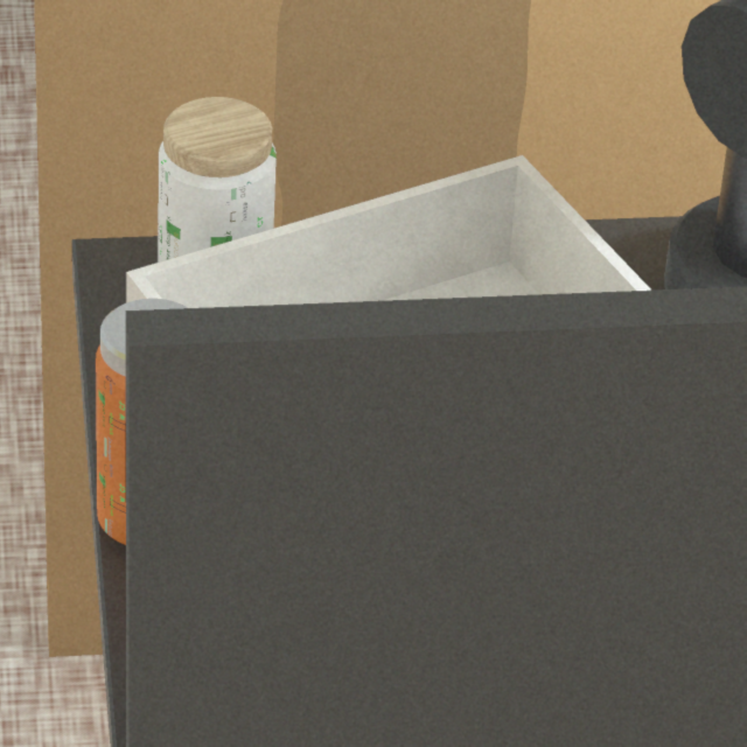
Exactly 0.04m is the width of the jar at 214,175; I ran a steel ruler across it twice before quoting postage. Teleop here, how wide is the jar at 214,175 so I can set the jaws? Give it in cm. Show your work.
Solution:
True size = 4.0 cm (as stated)
There's nothing to calculate: the width is 4.0 cm.
